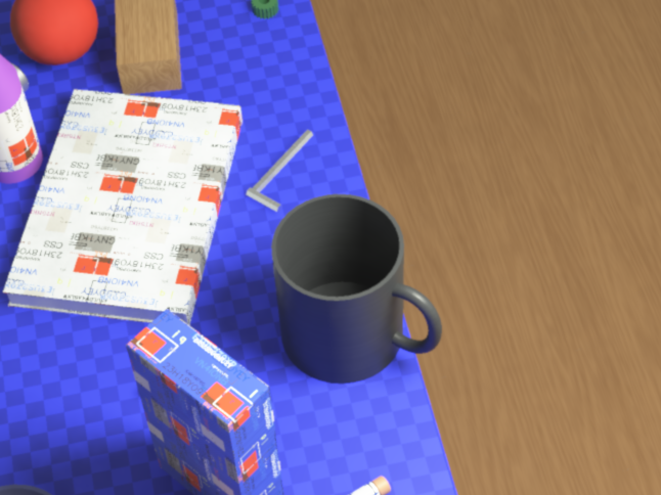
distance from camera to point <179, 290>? 109.9 cm.
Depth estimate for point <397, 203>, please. 214.6 cm.
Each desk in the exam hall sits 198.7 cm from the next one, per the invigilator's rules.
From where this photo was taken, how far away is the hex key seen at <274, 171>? 118.2 cm.
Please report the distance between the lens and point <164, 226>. 113.6 cm.
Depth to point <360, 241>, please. 107.1 cm.
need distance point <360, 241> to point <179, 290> 14.4 cm.
